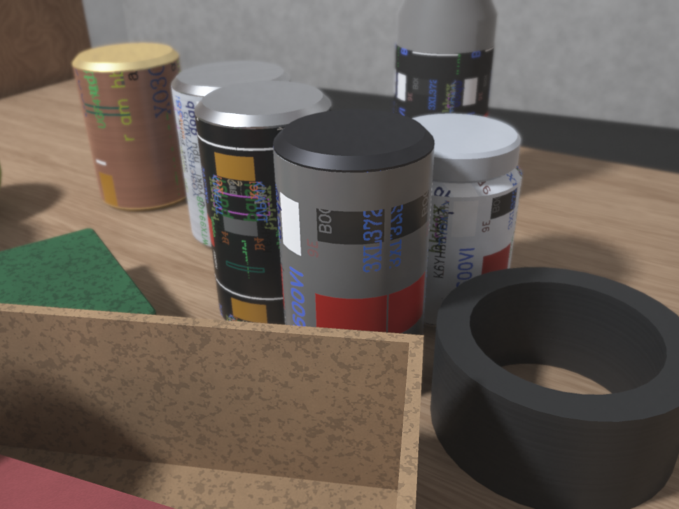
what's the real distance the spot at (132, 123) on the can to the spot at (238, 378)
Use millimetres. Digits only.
271
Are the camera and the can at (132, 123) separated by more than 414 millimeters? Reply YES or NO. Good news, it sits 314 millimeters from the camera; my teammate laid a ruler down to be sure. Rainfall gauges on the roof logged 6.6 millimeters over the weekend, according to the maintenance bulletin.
NO
